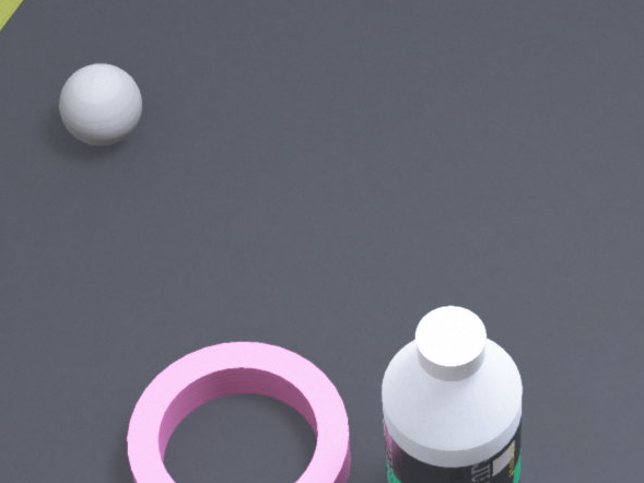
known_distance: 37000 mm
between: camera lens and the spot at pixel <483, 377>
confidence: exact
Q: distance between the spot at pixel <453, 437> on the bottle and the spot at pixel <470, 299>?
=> Roughly 178 mm.
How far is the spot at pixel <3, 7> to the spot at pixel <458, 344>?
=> That's roughly 1274 mm.
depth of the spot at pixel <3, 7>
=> Somewhere near 2321 mm.
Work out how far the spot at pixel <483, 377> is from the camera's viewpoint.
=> That 37000 mm doesn't fit this picture. I'd estimate 1133 mm.
